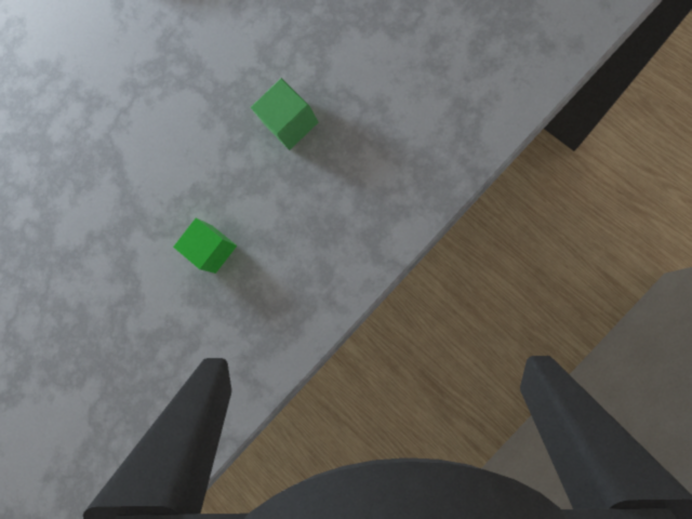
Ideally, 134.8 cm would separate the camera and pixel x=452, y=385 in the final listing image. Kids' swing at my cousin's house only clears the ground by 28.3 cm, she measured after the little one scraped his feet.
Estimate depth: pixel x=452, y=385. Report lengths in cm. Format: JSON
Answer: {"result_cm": 115.6}
